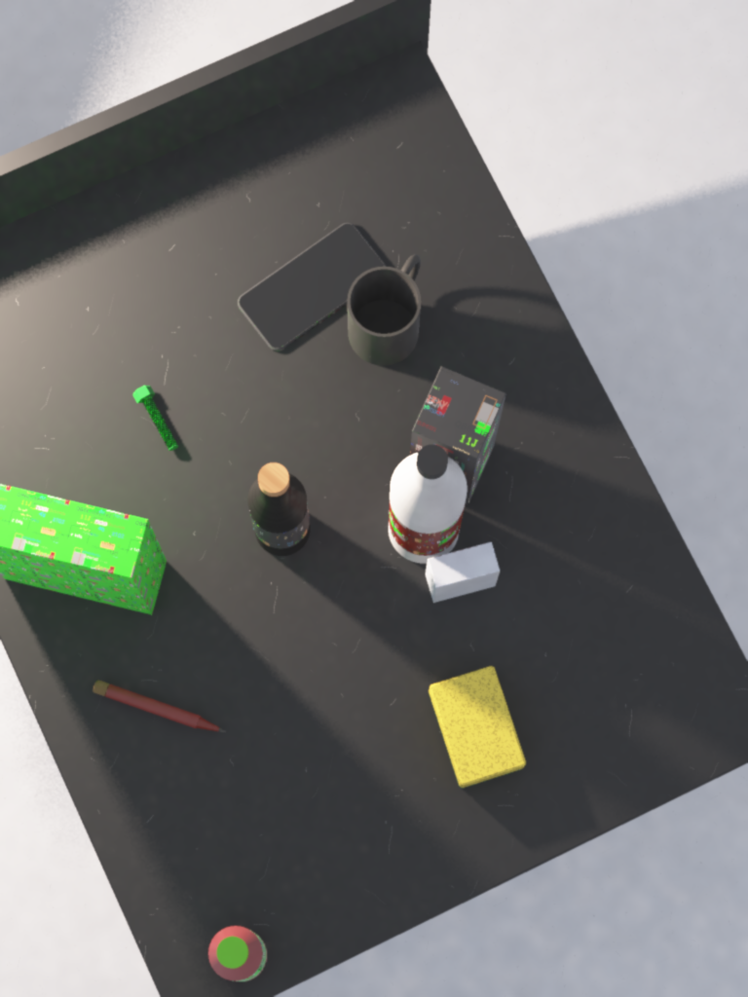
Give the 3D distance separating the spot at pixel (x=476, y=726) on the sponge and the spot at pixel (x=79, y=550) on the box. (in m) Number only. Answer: 0.45
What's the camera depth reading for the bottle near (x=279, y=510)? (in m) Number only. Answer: 2.13
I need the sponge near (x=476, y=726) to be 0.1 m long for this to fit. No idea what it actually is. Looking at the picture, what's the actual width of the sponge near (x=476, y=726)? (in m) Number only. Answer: 0.07
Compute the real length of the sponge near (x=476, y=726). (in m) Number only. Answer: 0.11
